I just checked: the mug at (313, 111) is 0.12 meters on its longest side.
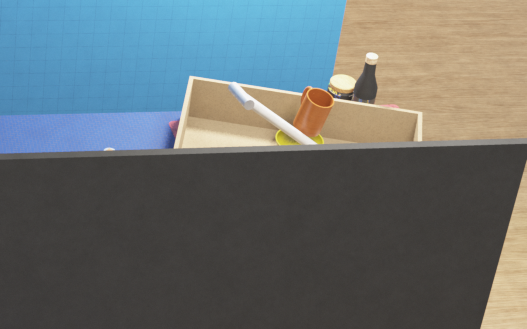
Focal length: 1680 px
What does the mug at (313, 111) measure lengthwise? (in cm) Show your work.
Physical size = 12.0 cm (your figure)
No estimate is needed, so the answer is 12.0 cm.
